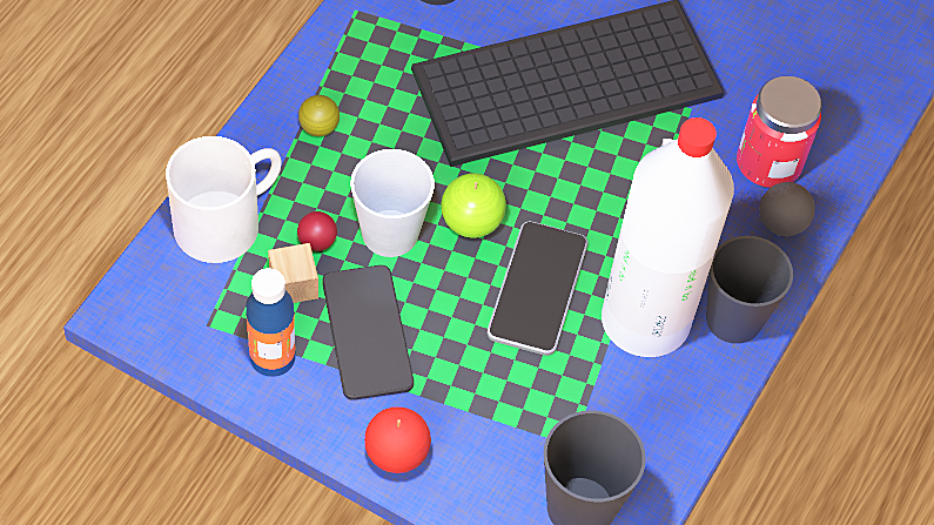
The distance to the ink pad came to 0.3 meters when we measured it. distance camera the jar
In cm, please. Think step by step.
Physical size ≈ 11.6 cm
Opposite edges: (762, 184), (798, 77)
Apparent size = √((798 − 762)² + (184 − 77)²) = 113 px
Focal length ≈ 1930 px
Distance from the camera = focal length × physical size / apparent size = 1930 × 11.6 / 113 = 198.1 cm
